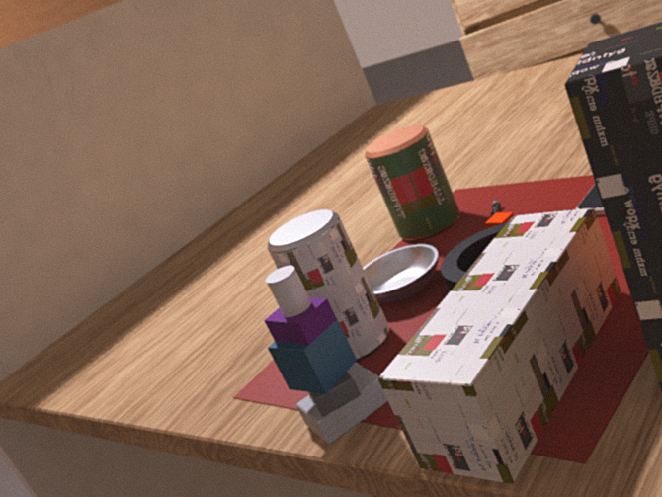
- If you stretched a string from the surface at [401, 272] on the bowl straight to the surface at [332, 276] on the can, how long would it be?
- About 15.8cm.
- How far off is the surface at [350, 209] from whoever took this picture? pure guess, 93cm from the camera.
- About 101.9cm.
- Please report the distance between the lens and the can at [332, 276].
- About 61.4cm.
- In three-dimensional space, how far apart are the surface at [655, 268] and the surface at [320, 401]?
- About 25.3cm.
